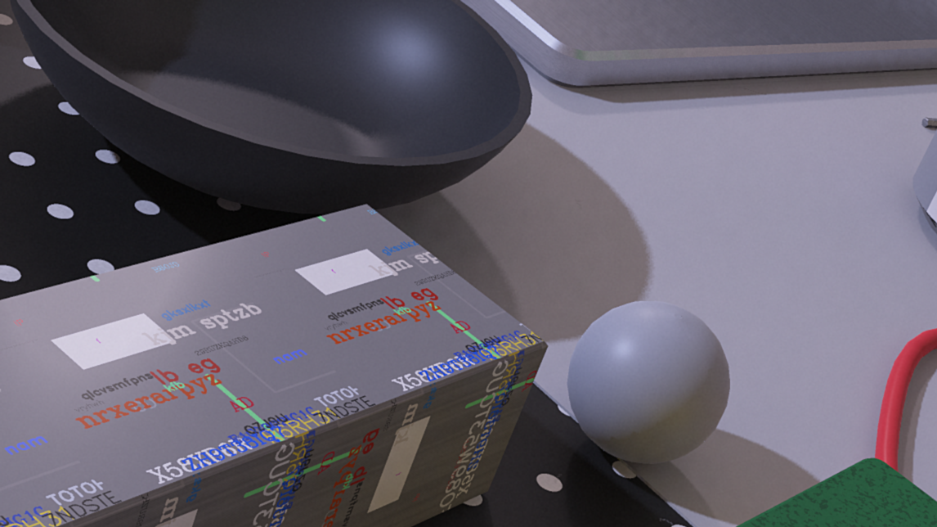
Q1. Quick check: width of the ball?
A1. Maybe 3.3 cm.

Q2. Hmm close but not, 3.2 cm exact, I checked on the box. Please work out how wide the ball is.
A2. Based on your figure, 3.2 cm.

